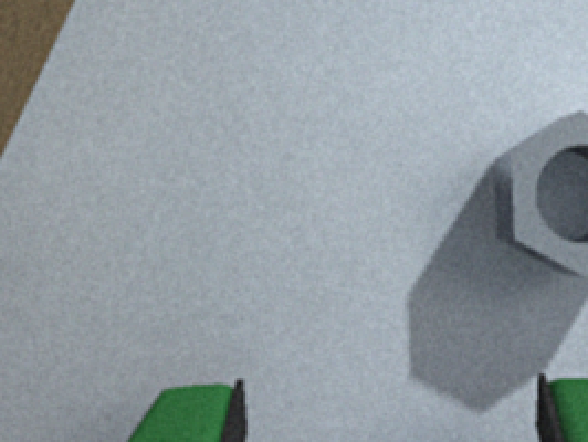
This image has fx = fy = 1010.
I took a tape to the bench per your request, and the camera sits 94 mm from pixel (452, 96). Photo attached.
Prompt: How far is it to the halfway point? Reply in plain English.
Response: Going by the figure you gave, it's 47 mm.

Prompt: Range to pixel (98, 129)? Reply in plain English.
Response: 93 mm.

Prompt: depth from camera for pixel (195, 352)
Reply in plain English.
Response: 93 mm.

